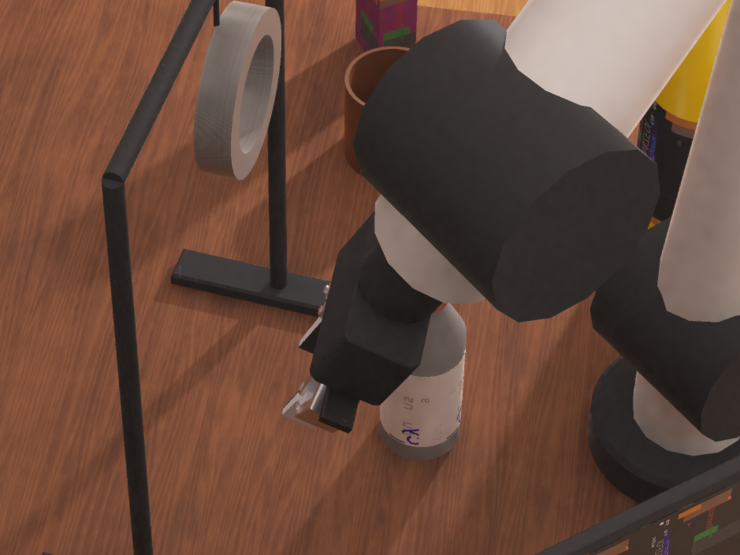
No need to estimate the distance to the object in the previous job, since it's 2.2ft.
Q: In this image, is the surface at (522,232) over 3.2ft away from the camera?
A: yes
